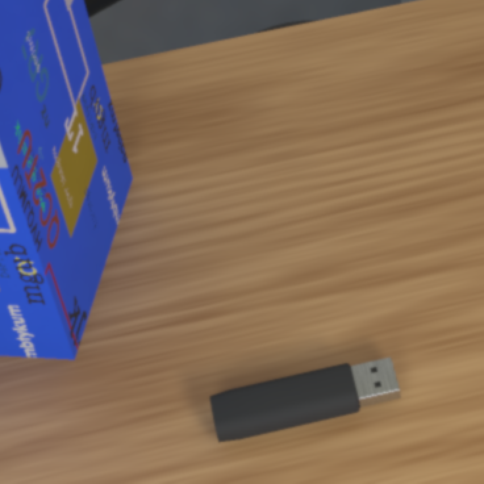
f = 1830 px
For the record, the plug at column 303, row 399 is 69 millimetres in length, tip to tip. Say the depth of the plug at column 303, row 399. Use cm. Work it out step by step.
Physical size ~ 6.9 cm (given)
Edges: (213, 419), (396, 377)
Size in pixels = sqrt((396 - 213)**2 + (419 - 377)**2) = 188 px
Depth = focal length * physical size / size in pixels = 1830 * 6.9 / 188 = 67.2 cm
